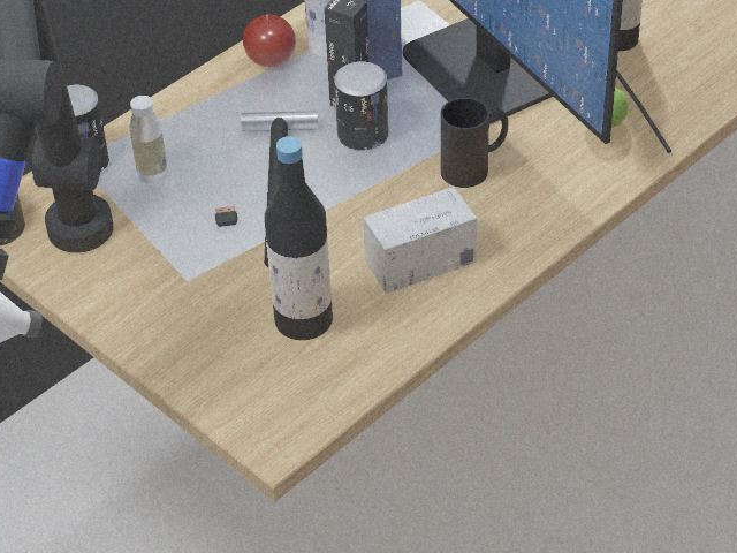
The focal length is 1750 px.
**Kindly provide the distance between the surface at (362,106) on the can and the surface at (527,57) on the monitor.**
0.25 m

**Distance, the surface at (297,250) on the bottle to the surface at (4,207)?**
0.39 m

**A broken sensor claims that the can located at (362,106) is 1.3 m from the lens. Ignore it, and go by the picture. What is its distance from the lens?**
2.44 m

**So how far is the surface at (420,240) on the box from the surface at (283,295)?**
0.2 m

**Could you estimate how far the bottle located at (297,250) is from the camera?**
2.14 m

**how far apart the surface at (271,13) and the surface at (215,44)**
0.13 m

